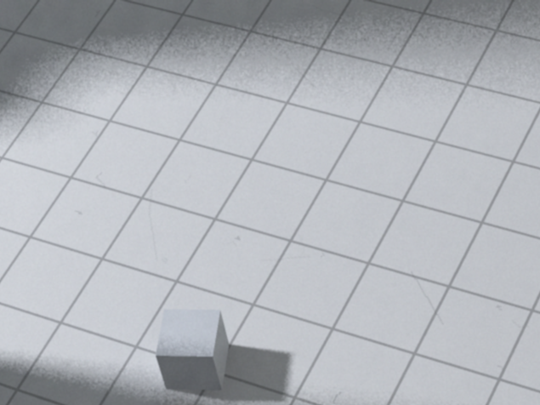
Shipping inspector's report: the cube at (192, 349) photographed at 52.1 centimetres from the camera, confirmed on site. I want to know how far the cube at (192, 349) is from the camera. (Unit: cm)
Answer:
Depth: 52.1 centimetres.
